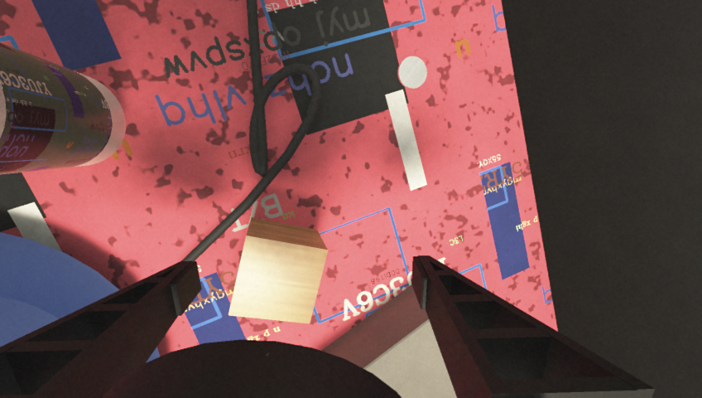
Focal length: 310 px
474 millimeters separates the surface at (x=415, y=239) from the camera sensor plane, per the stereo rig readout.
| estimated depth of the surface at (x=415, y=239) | 474 millimeters |
